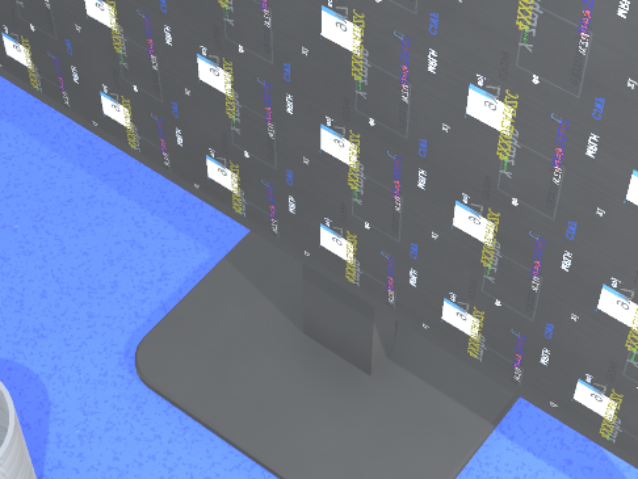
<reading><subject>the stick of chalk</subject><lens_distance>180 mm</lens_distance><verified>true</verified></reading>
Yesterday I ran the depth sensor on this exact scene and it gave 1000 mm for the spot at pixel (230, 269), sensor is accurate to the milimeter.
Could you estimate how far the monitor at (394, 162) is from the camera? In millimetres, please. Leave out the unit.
754

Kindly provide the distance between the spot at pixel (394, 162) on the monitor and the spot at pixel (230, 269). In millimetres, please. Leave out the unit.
272

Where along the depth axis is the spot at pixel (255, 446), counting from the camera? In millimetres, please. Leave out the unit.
917

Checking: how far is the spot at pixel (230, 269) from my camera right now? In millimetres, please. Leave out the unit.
1000

